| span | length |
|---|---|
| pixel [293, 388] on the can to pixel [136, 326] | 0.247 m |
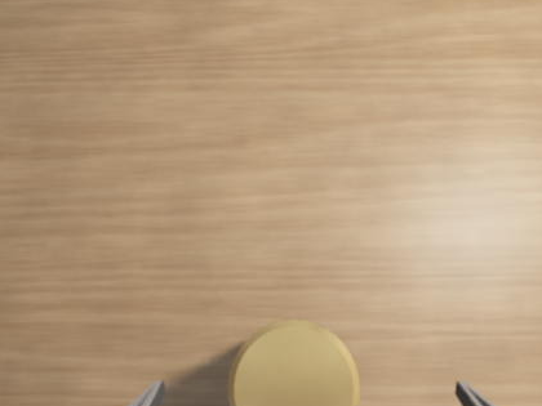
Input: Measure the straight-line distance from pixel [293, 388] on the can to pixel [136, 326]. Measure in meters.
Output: 0.247 m
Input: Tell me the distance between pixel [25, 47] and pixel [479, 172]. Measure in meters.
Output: around 0.649 m
